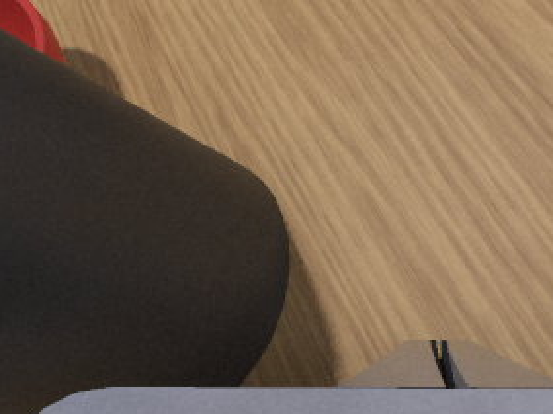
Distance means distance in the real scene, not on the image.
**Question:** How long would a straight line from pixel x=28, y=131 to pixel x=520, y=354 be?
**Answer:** ~11 cm.

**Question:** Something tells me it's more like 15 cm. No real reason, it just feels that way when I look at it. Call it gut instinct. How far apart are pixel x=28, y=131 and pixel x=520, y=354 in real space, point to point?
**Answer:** ~11 cm.

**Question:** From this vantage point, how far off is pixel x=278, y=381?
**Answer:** ~18 cm.

